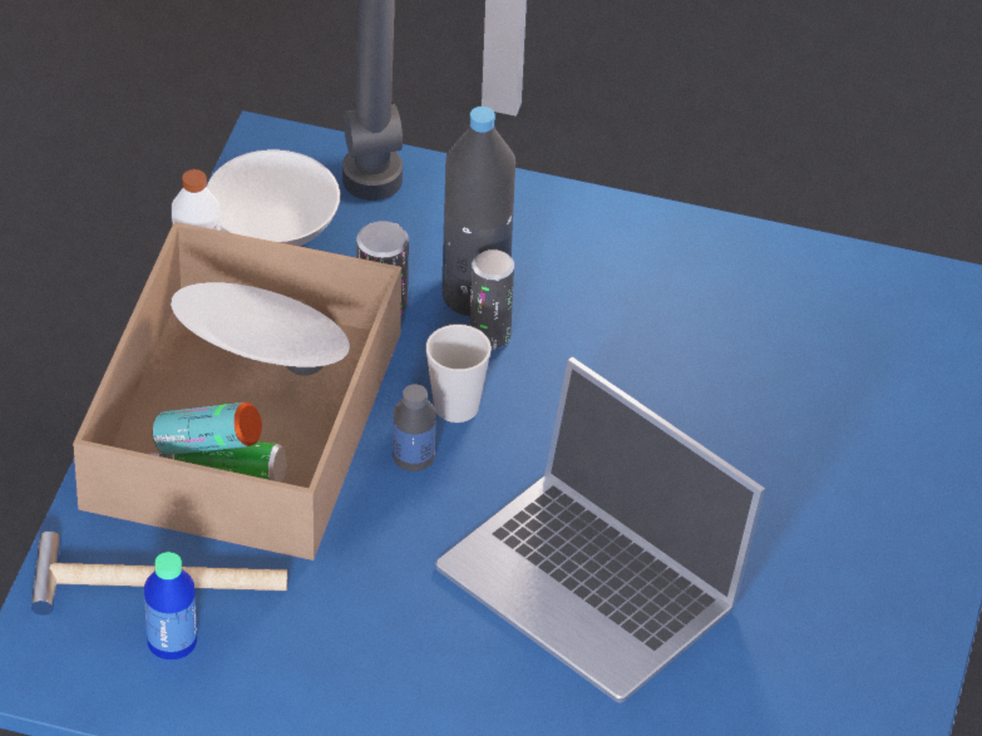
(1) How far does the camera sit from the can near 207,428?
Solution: Approximately 4.44 m.
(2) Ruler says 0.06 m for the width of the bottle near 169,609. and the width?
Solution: 0.06 m.
